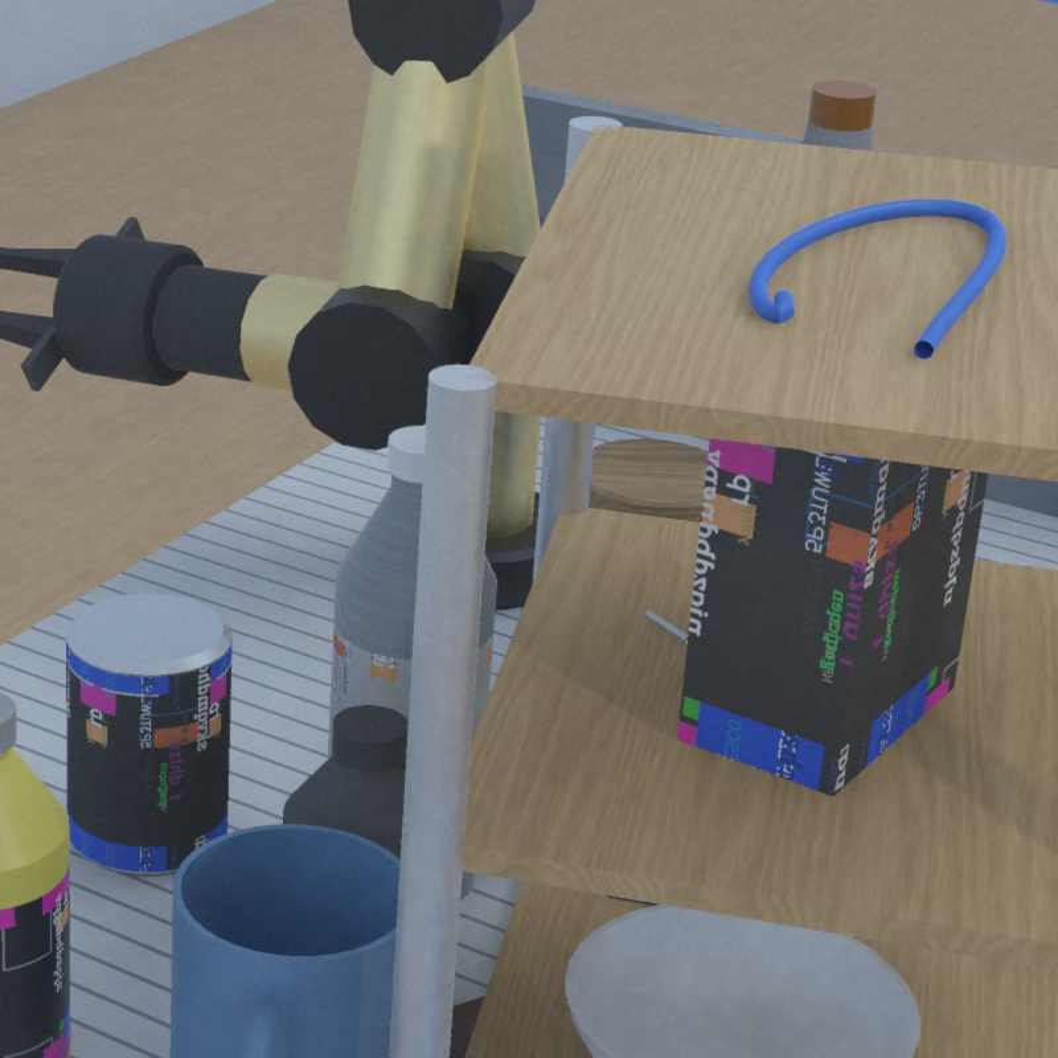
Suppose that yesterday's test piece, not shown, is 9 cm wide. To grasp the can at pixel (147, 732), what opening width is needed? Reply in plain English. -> The true width of the can at pixel (147, 732) is 7 cm.
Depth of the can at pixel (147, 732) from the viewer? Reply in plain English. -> The can at pixel (147, 732) sits 116 cm from the camera.
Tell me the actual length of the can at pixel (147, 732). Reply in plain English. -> Along its longest axis, the can at pixel (147, 732) measures 13 cm.
